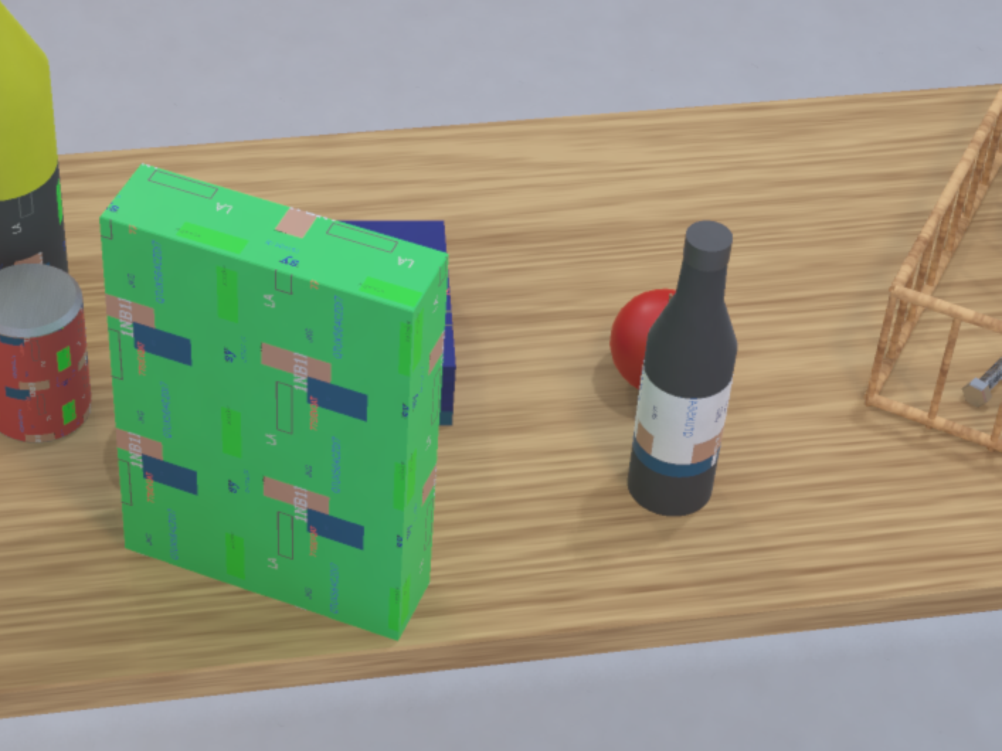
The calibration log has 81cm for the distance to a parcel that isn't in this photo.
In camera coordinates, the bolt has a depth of 175cm.
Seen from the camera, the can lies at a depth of 163cm.
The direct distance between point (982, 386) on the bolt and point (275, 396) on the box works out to 57cm.
